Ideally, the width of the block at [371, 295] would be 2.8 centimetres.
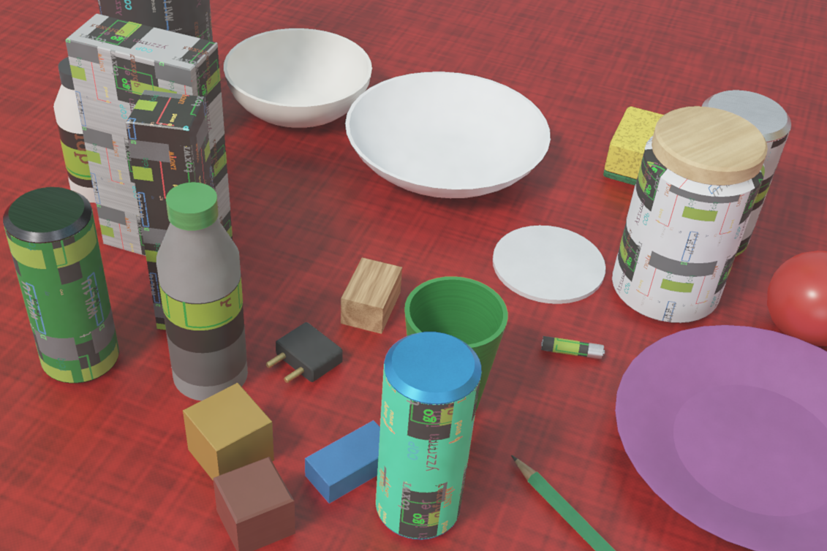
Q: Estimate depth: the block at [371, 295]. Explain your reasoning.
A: Physical size ≈ 3.8 cm
Endpoints: (346, 289), (395, 301)
Size in the image = √((395 − 346)² + (301 − 289)²) = 50 px
Focal length ≈ 1060 px
Distance from the camera = focal length × physical size ÷ size in the image = 1060 × 3.8 ÷ 50 = 80.6 cm
